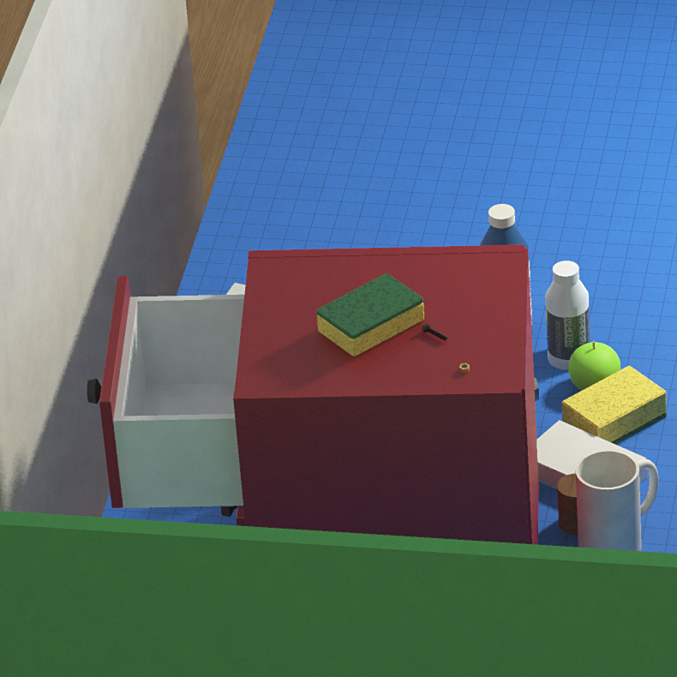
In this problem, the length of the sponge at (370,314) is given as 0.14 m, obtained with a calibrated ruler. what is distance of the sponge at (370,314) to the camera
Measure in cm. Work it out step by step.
Real span = 14.0 cm (as stated)
Endpoints: (326, 337), (413, 292)
Apparent span = √((413 - 326)² + (337 - 292)²) = 98 px
Focal length ≈ 4590 px
Distance = focal length × real span / apparent span = 4590 × 14.0 / 98 = 655.7 cm
